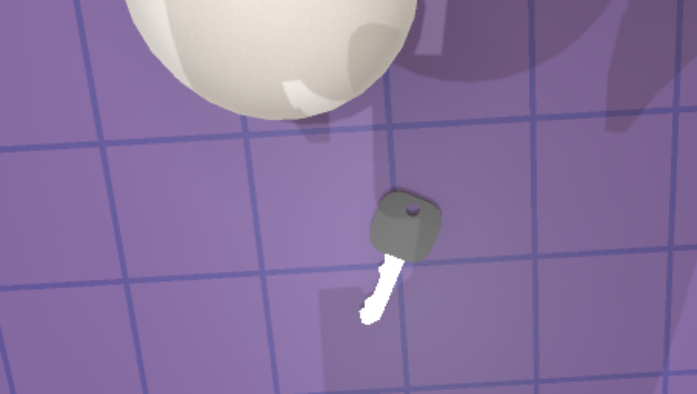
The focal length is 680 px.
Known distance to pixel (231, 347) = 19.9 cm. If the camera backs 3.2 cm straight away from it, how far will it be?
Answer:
23.1 cm
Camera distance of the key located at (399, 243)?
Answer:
Roughly 18.7 cm
